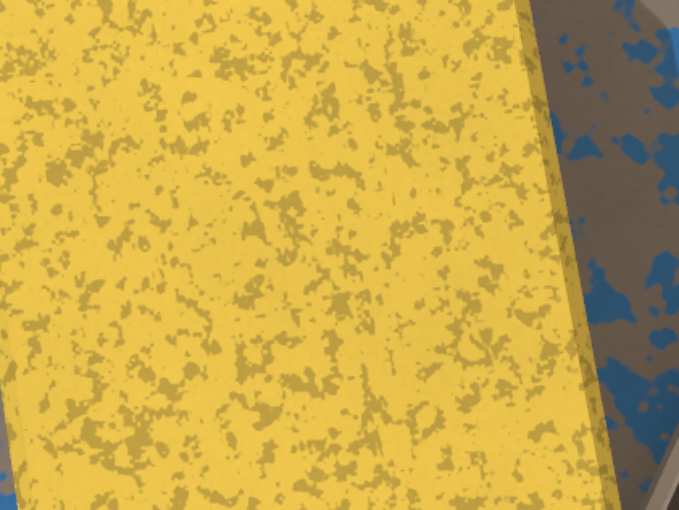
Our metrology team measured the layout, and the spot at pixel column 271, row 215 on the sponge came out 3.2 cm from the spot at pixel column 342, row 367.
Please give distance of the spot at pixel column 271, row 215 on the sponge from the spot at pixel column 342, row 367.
3.2 cm
